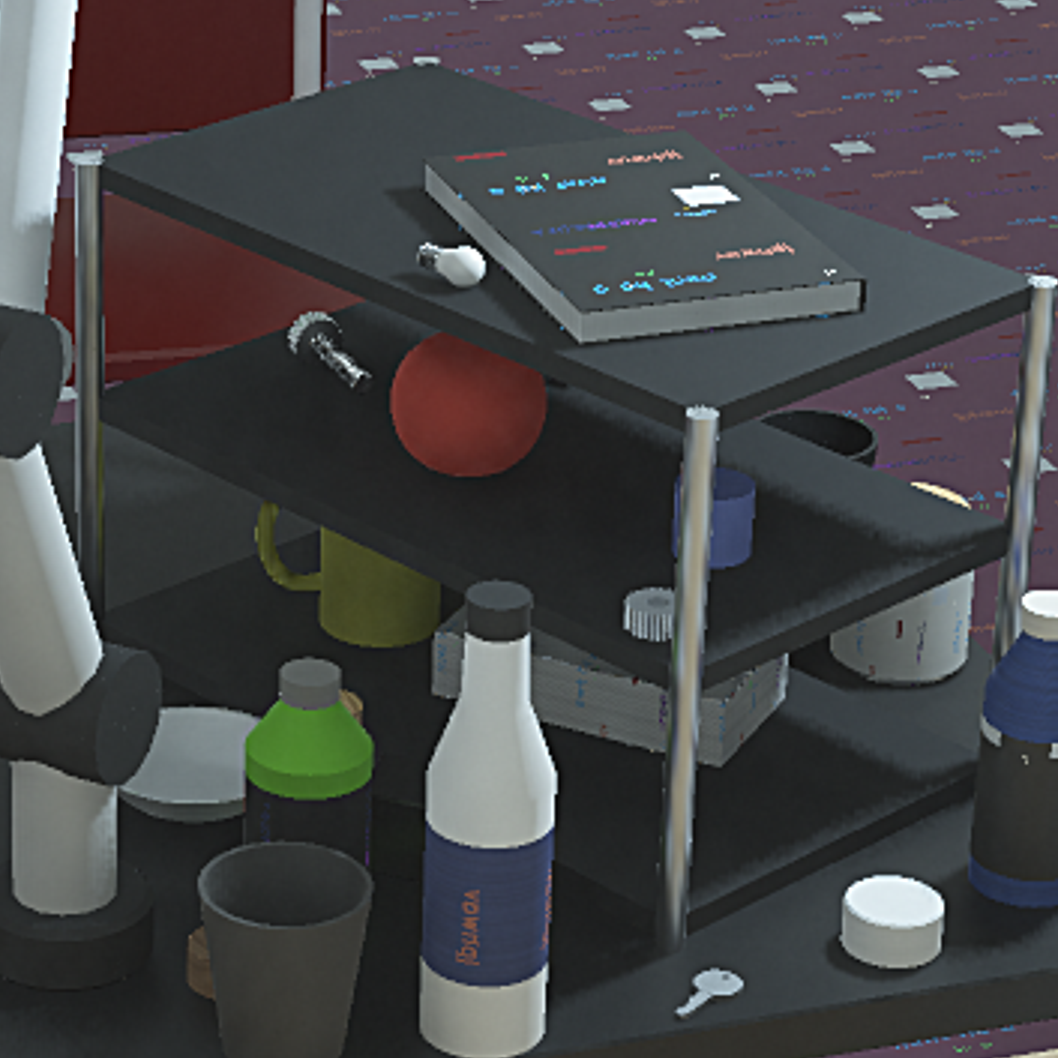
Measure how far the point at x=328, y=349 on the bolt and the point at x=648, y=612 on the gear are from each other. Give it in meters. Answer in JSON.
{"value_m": 0.35}
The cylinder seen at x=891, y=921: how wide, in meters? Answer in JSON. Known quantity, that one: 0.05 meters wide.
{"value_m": 0.05}
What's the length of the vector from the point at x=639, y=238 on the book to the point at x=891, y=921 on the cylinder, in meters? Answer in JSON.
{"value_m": 0.38}
